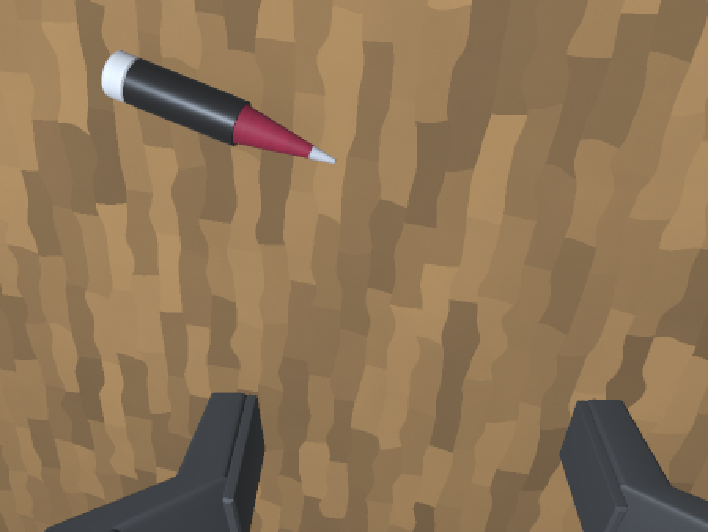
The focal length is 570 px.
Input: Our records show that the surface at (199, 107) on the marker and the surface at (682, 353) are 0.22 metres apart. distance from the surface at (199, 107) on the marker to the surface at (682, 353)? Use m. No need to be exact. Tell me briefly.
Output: 0.22 metres, going by the figure you gave.
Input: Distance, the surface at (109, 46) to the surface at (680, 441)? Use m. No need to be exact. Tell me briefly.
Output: Straight line: 0.3 metres.
